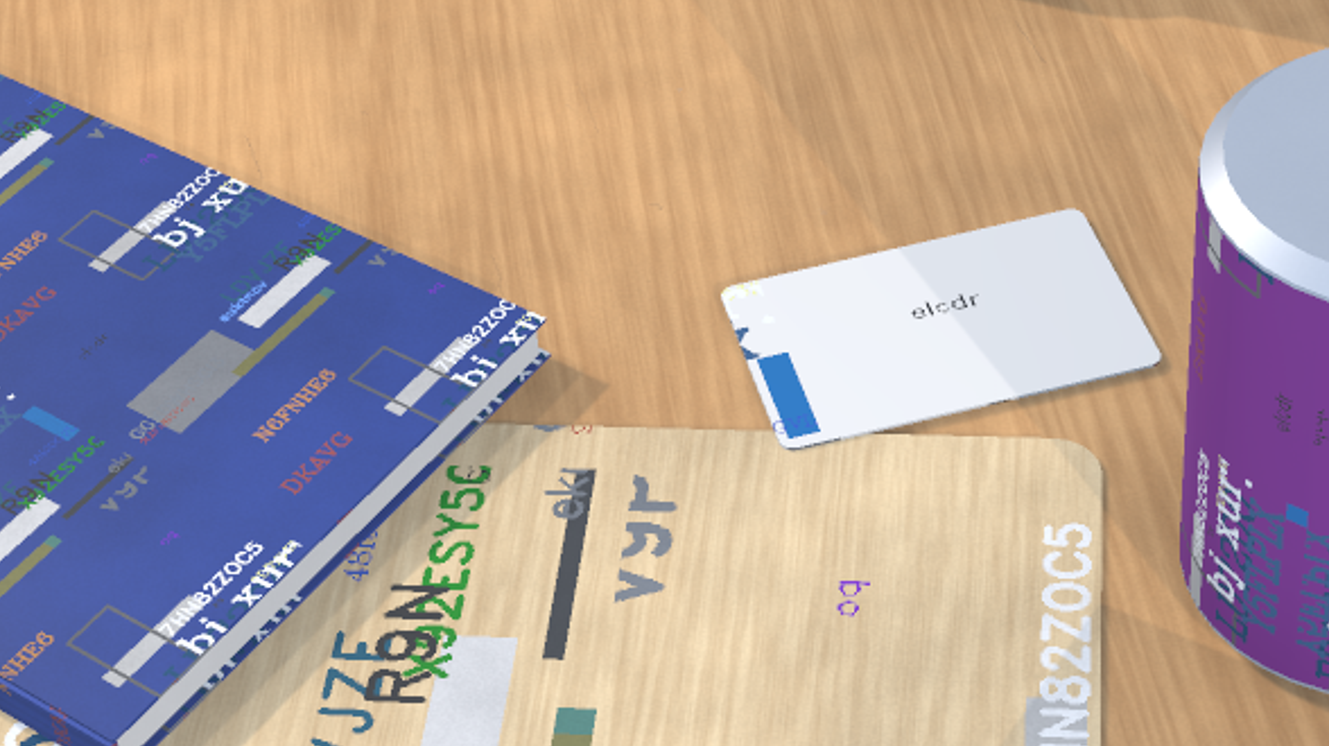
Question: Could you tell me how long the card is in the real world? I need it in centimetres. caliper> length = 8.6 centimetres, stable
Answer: 8.6 centimetres

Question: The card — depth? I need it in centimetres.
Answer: 68.3 centimetres

